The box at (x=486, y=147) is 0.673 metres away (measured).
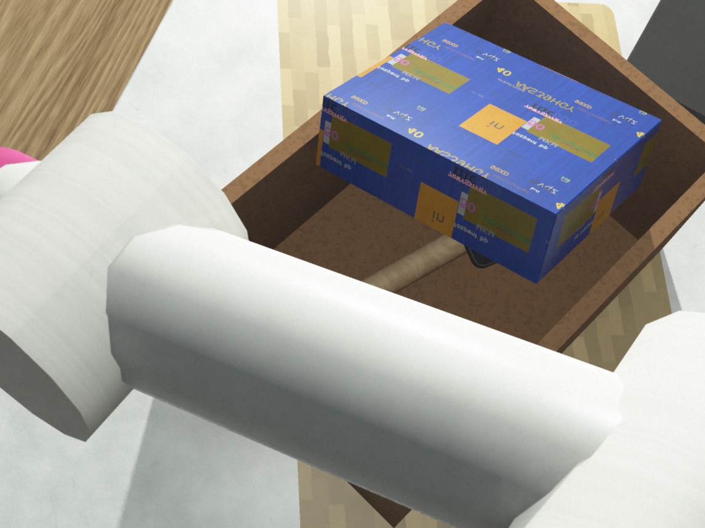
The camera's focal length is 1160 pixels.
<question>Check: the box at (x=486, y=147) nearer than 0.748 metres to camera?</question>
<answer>Yes</answer>
